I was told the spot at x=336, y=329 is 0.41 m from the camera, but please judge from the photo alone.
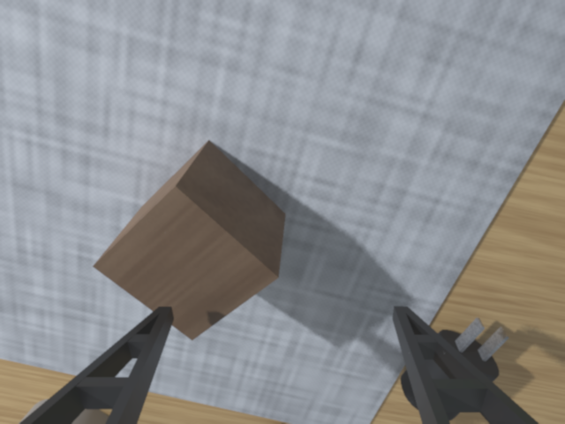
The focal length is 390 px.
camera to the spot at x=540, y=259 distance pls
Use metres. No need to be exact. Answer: 0.17 m
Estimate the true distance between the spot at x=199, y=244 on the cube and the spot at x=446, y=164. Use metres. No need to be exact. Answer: 0.1 m
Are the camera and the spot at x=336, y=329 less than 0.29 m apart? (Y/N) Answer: Y
